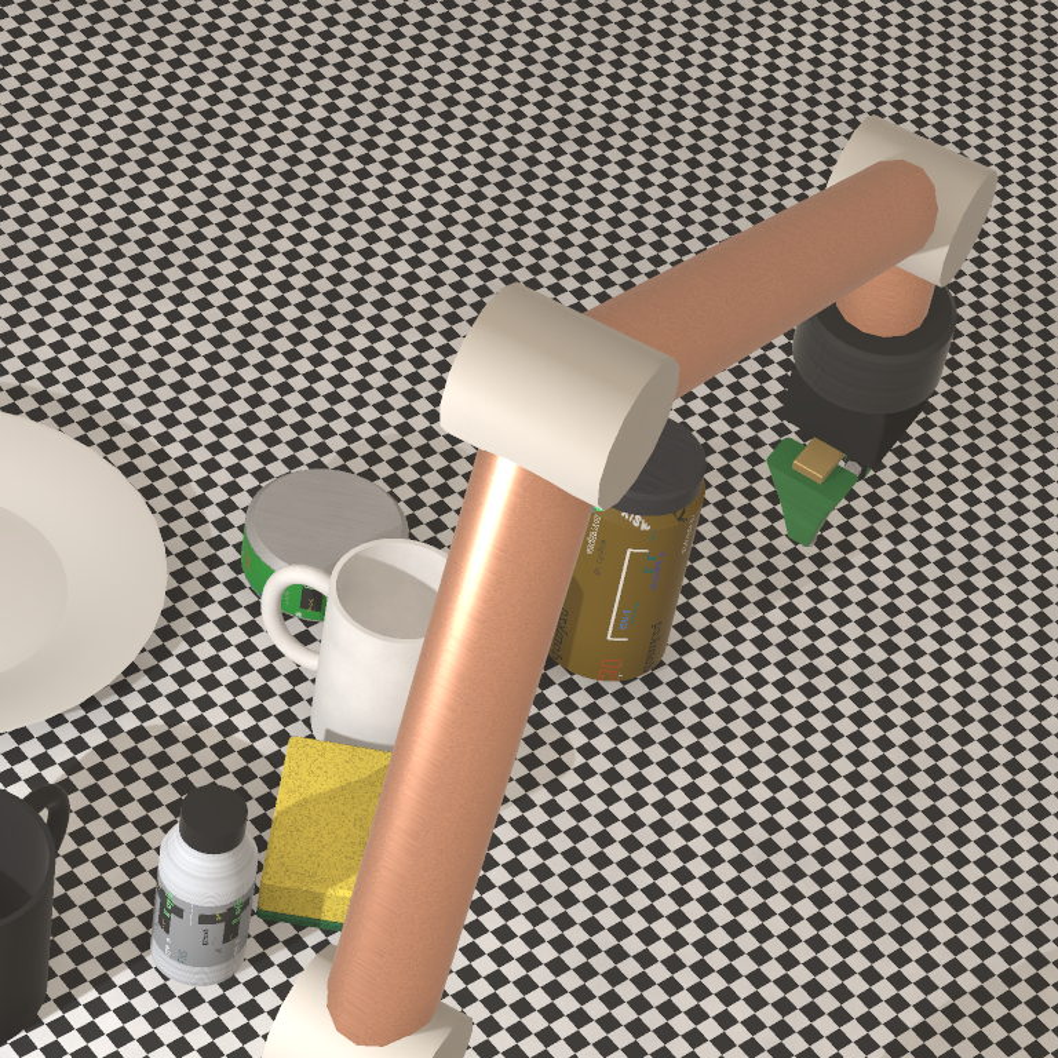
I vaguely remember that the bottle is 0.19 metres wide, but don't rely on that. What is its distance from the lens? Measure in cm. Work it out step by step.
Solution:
True size ≈ 4.3 cm
Edge pixels: (158, 879), (252, 891)
Apparent size = √((252 - 158)² + (891 - 879)²) = 95 px
Focal length ≈ 3370 px
Distance from the camera = focal length · true size / apparent size = 3370 · 4.3 / 95 = 152.5 cm
